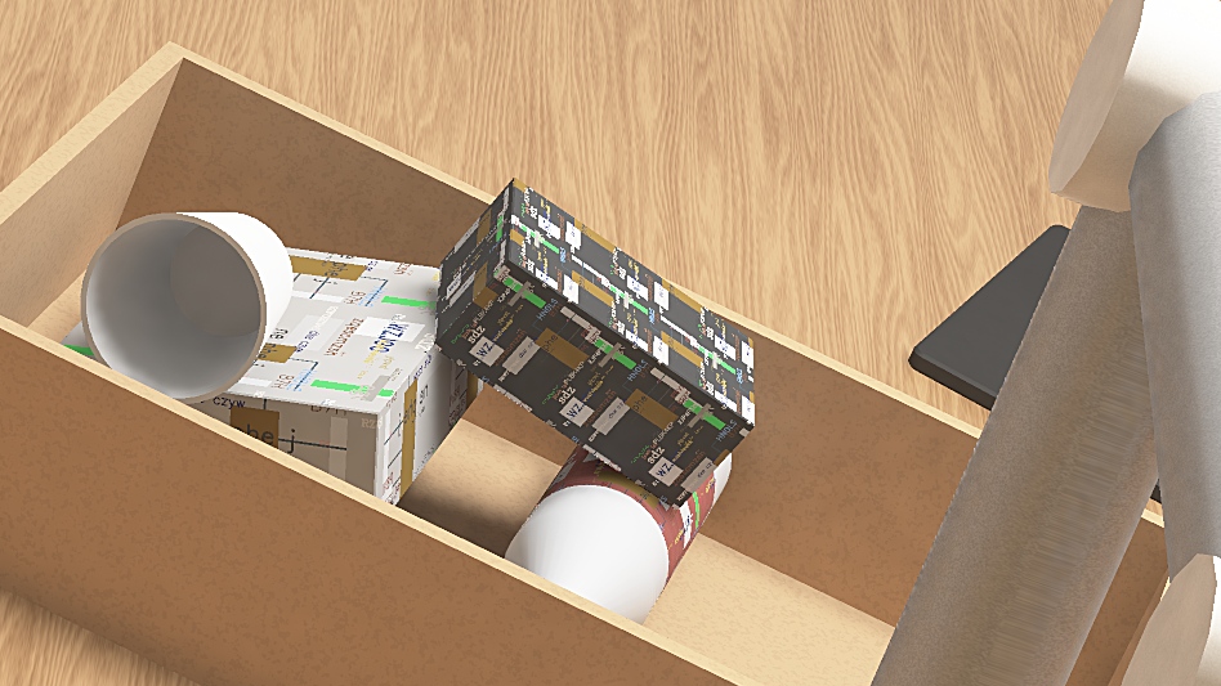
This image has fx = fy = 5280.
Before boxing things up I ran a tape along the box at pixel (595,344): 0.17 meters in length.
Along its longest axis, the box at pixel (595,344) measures 0.17 meters.
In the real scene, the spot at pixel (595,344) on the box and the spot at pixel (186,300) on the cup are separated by 0.2 meters, point to point.
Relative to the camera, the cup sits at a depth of 2.52 meters.
